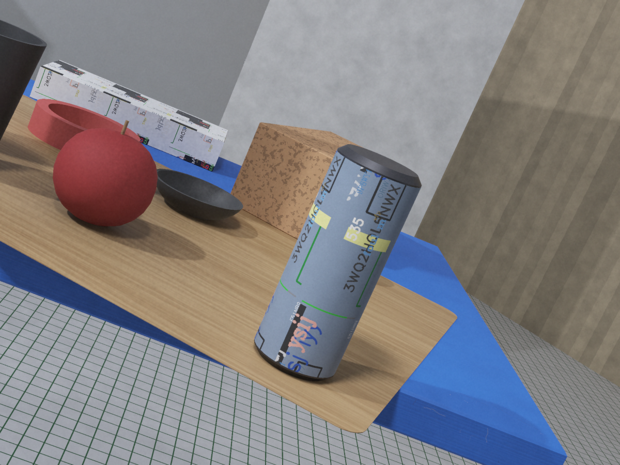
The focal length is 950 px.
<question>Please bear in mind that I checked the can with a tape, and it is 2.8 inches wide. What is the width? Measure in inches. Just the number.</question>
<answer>2.8</answer>
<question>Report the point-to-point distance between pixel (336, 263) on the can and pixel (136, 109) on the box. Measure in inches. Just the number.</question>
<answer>27.3</answer>
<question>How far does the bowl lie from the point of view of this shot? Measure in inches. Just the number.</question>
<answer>45.6</answer>
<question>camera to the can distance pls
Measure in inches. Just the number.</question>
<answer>29.1</answer>
